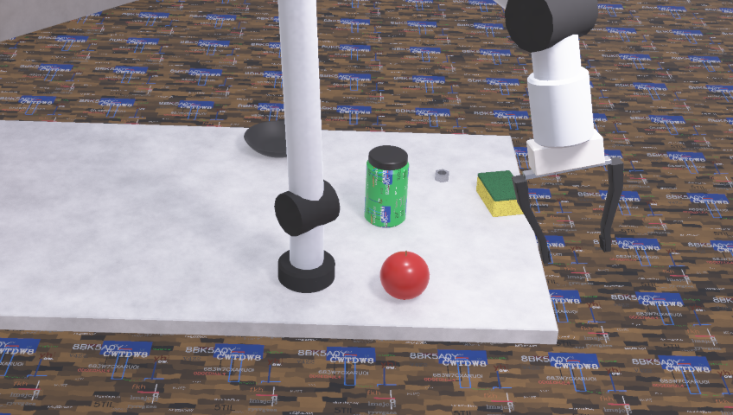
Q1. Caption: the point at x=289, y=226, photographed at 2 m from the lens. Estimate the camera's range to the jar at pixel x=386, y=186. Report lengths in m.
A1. 2.2 m

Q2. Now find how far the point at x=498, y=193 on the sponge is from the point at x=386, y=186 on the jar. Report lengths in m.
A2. 0.25 m

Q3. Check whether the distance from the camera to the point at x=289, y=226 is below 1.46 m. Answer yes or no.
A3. No

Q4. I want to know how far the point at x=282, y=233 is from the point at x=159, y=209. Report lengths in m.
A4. 0.26 m

